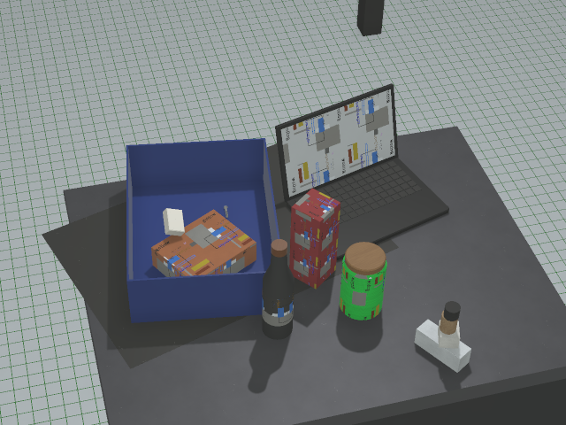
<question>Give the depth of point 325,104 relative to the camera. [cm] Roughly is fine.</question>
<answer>407 cm</answer>
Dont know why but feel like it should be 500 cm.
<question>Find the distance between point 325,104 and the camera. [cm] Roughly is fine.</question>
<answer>407 cm</answer>
